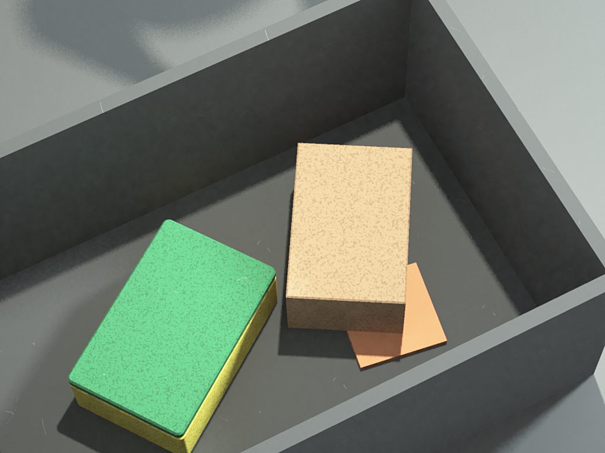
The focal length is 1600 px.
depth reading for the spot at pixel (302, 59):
32.3 inches
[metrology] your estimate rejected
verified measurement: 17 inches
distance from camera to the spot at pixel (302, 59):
17 inches
